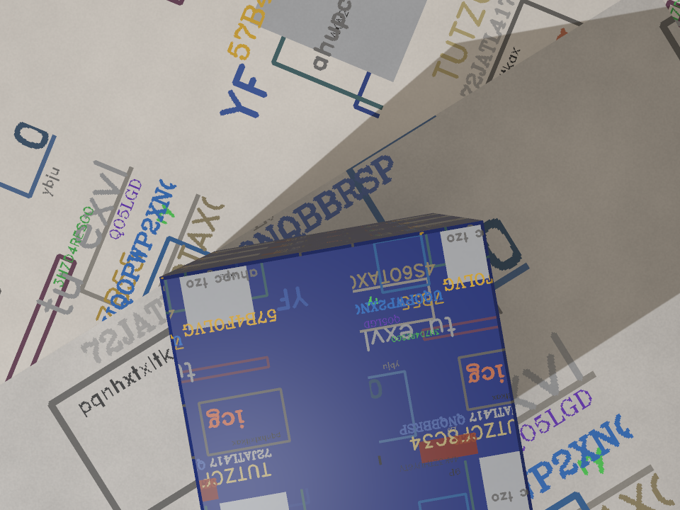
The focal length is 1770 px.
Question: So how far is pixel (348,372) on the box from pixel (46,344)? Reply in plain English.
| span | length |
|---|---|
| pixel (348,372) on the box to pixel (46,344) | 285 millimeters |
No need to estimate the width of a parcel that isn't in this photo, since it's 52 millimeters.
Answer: Pixel (348,372) on the box and pixel (46,344) are 285 millimeters apart.

